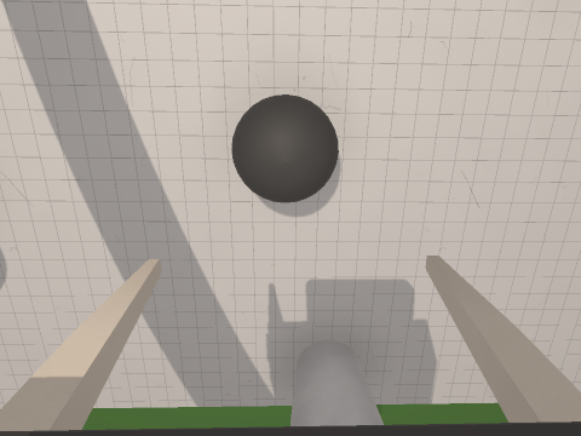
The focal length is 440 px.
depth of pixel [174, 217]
Pixel [174, 217] sits about 32.8cm away.
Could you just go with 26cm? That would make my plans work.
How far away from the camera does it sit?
Roughly 32.8cm from the viewpoint.
